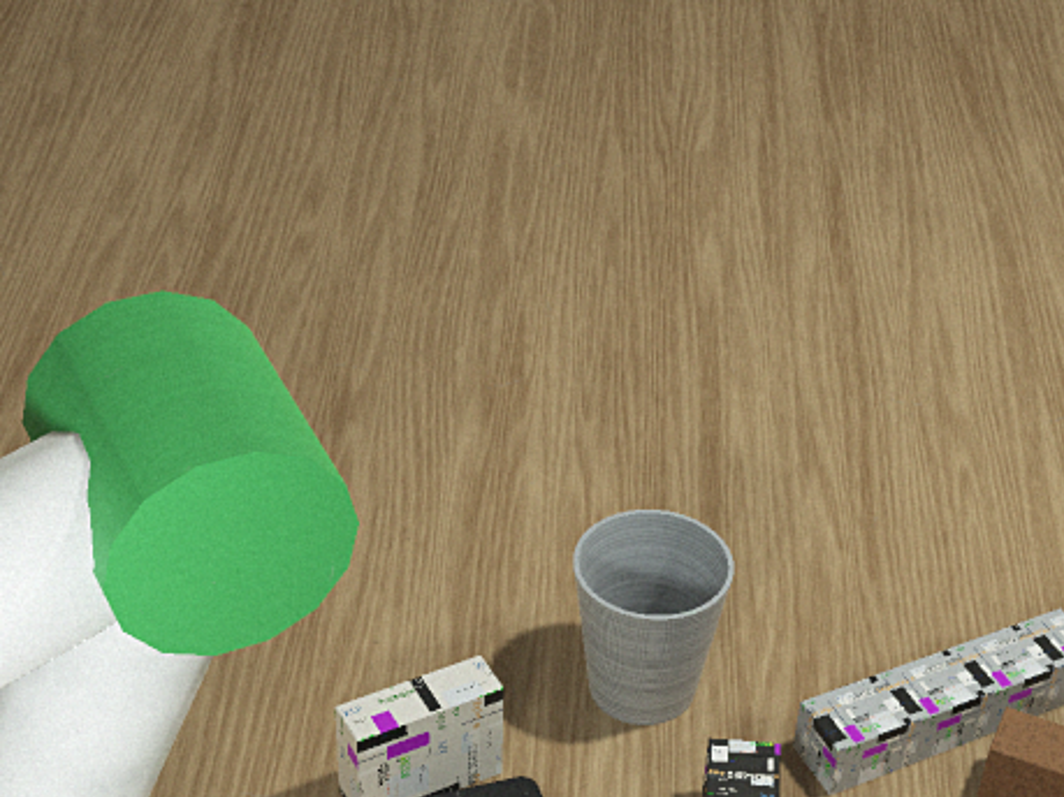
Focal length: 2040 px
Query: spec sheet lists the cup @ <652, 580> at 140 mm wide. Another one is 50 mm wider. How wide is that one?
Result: Going by the figure you gave, it's 190 mm.
